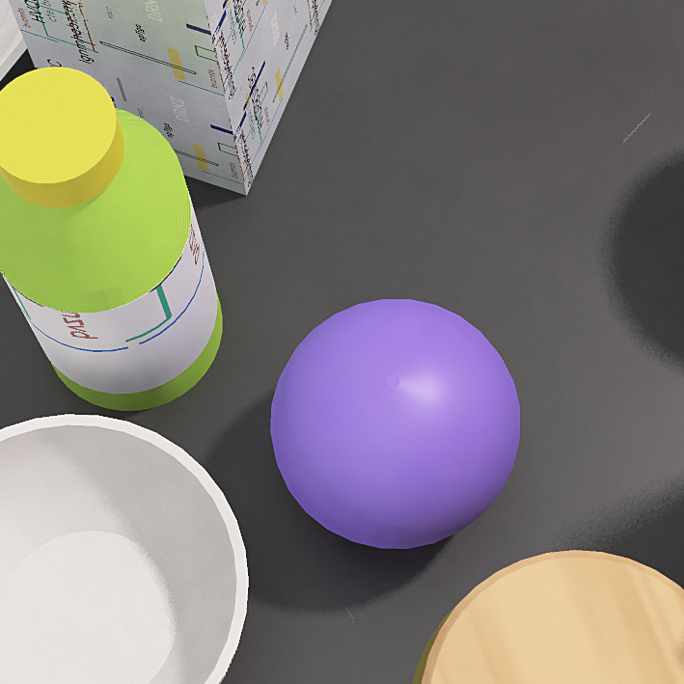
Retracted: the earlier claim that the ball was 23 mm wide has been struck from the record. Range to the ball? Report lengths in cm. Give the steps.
Physical size ~ 6.5 cm
Opposite edges: (271, 424), (519, 424)
Size in the image = 519 - 271 = 248 px
Focal length ~ 1900 px
Depth = focal length * physical size / size in the image = 1900 * 6.5 / 248 = 49.8 cm
